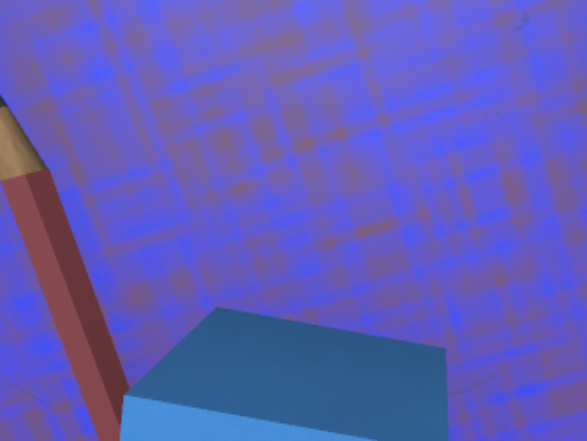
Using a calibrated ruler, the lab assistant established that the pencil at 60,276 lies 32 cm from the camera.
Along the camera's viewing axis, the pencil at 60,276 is 32 cm out.
